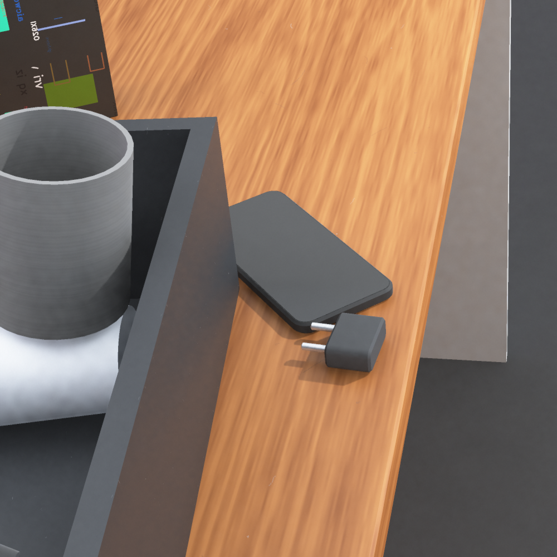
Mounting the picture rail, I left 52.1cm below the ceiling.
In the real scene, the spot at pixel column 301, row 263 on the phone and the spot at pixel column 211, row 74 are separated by 29cm, point to point.
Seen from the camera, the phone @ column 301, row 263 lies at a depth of 83.5cm.
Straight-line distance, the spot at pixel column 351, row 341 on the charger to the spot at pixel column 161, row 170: 14.5cm.
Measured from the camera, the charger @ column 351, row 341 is 75.7cm away.
